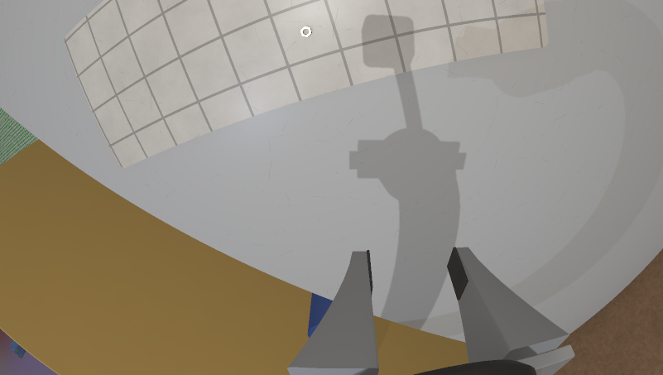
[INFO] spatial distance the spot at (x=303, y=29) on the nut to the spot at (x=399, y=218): 25 centimeters
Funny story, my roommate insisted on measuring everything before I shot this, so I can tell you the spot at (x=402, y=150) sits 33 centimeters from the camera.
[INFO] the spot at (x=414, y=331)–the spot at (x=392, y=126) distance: 69 centimeters
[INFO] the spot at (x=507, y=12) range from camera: 24 centimeters
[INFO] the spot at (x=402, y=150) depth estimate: 33 centimeters
